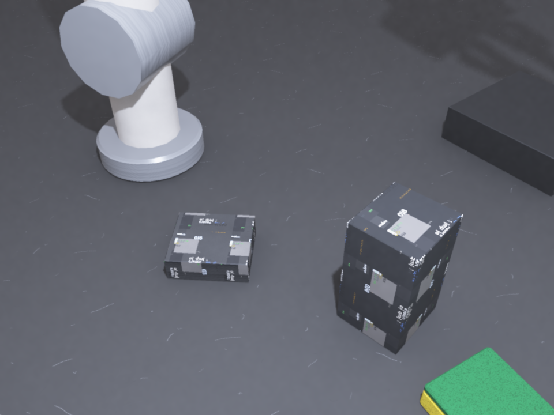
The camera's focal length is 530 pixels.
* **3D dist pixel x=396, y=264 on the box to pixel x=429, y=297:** 8 centimeters.
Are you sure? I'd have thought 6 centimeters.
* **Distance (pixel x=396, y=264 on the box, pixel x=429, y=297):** 8 centimeters.
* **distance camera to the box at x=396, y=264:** 42 centimeters.
